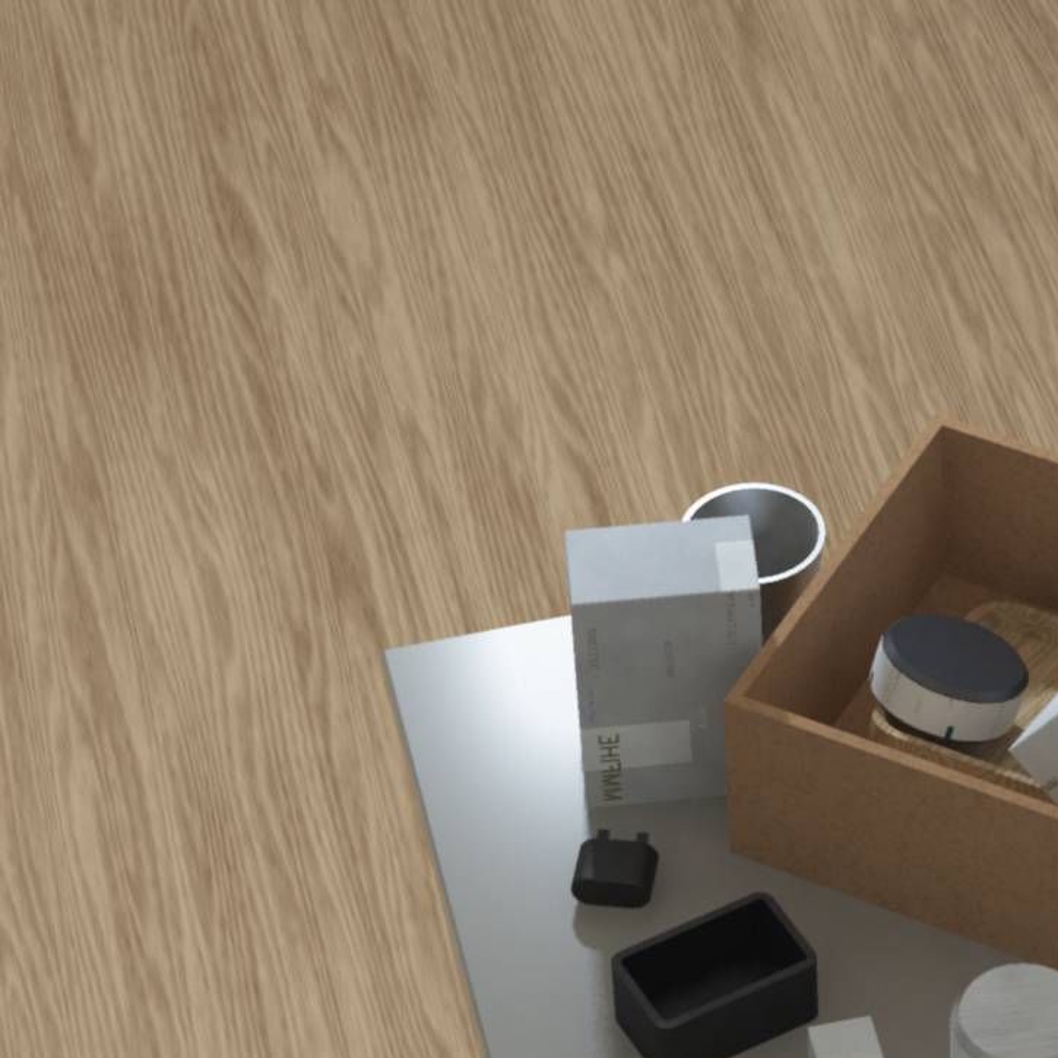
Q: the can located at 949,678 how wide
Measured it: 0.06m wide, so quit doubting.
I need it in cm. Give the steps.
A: Physical size = 6.0 cm (given)
No estimate is needed, so the answer is 6.0 cm.
